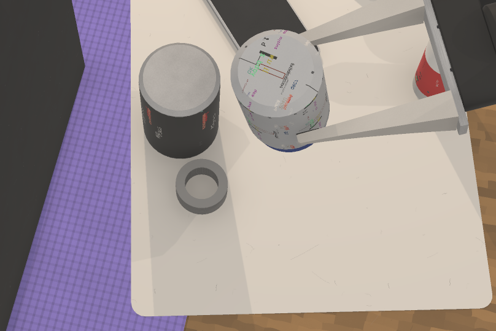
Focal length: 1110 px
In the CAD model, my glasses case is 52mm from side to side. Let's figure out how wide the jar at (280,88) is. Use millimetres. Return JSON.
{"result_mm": 62}
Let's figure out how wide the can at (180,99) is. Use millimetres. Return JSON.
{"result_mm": 71}
